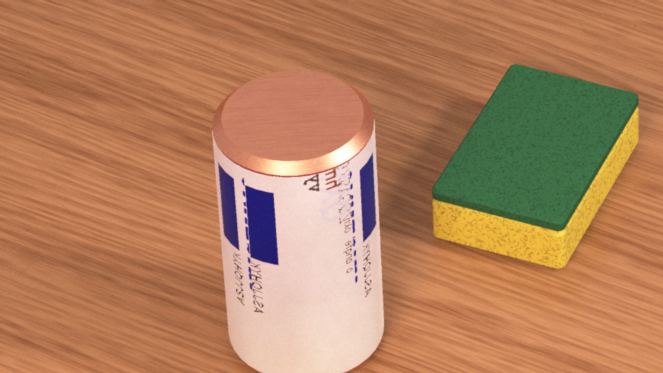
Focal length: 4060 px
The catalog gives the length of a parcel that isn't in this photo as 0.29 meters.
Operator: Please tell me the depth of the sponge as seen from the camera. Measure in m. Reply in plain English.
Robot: The camera sees the sponge at a depth of 1.77 meters.
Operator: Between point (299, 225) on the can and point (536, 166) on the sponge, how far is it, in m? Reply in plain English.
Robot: In the real scene, point (536, 166) on the sponge and point (299, 225) on the can are separated by 0.16 meters, point to point.
